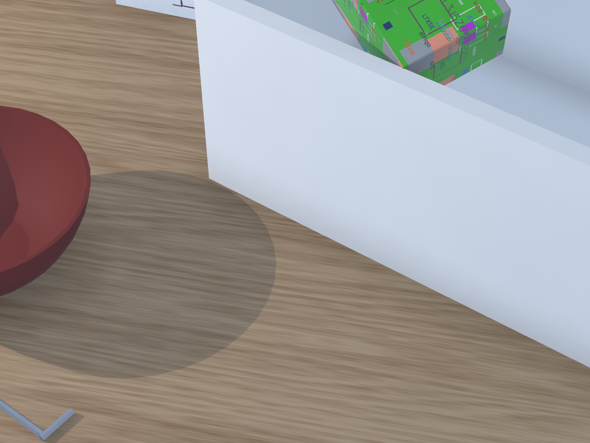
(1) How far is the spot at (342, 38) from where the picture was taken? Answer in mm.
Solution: roughly 1140 mm
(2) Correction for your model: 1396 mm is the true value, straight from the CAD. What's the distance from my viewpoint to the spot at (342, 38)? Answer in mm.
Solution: 1396 mm
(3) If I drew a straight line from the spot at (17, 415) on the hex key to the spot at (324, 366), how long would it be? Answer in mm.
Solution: roughly 247 mm
